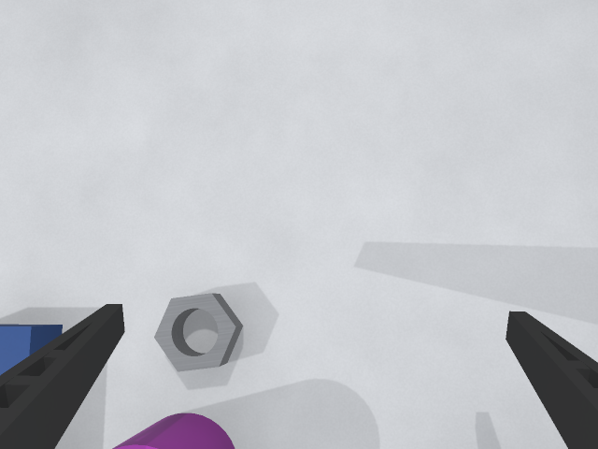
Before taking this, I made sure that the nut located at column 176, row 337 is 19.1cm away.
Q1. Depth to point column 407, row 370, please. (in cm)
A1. 19.1cm

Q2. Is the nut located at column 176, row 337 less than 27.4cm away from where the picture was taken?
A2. yes

